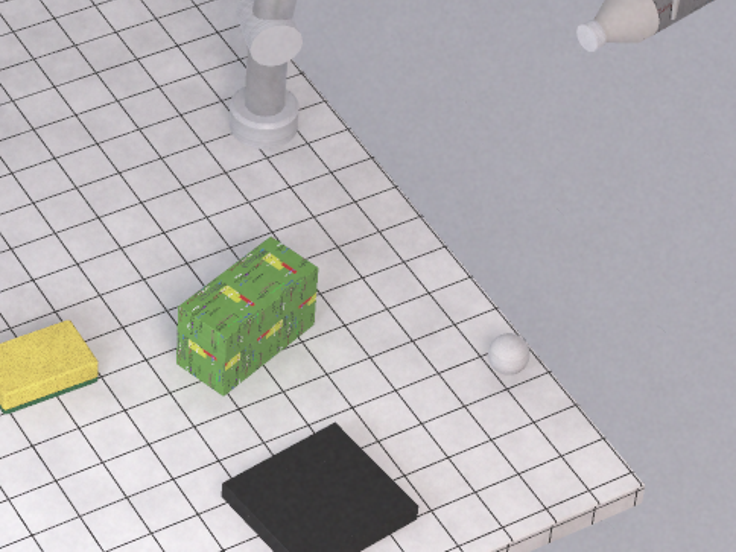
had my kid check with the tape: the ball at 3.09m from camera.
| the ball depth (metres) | 3.09 |
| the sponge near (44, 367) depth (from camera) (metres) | 3.03 |
